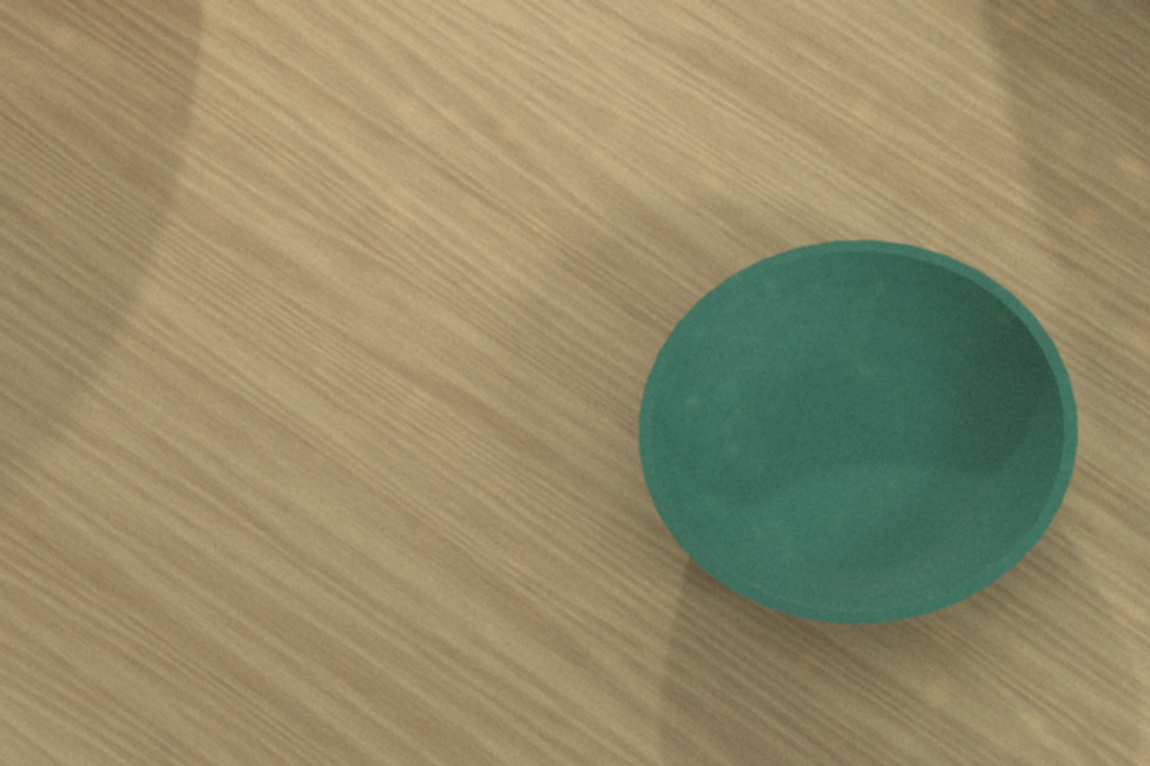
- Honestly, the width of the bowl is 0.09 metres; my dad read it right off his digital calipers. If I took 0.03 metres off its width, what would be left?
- 0.06 metres
